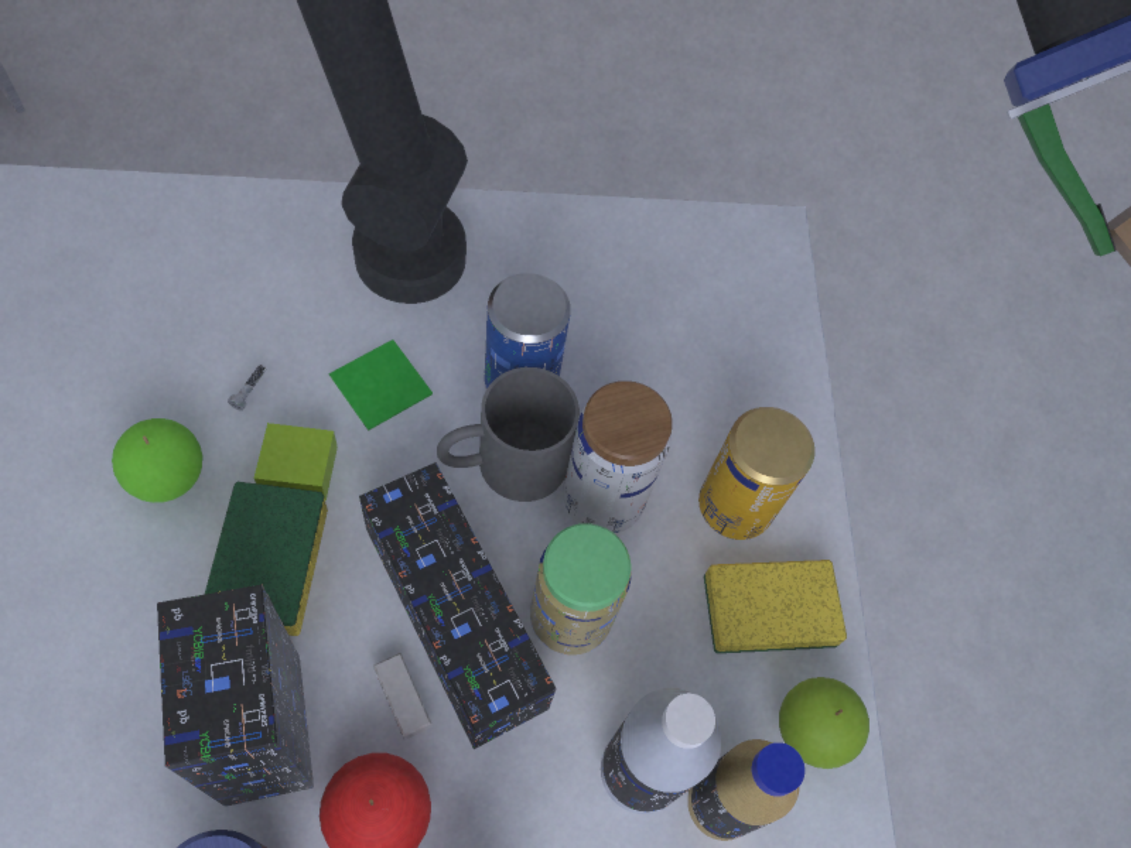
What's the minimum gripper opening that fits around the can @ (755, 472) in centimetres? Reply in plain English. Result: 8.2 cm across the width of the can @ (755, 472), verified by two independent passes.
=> Based on your figure, 8.2cm.
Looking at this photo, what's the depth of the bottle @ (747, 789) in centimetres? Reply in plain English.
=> The camera is 88.3cm from the bottle @ (747, 789).
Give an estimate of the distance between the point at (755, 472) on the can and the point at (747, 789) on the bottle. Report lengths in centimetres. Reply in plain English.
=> I get 30.6cm.
